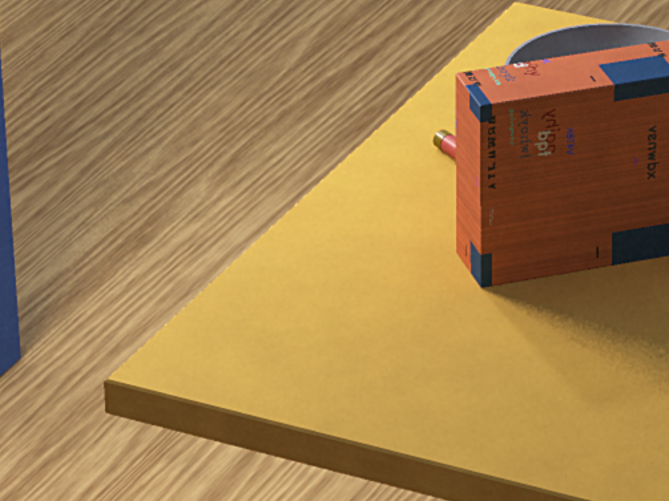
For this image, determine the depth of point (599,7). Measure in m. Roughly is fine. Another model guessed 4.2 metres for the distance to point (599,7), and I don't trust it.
~5.5 metres
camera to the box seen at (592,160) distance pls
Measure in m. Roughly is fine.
~3 metres
